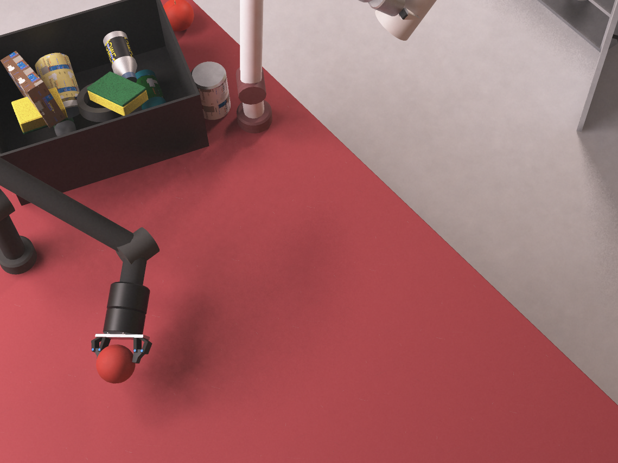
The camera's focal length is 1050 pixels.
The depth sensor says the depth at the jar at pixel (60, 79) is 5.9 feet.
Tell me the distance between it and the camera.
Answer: 5.9 feet.
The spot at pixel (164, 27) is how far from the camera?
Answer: Around 6.2 feet.
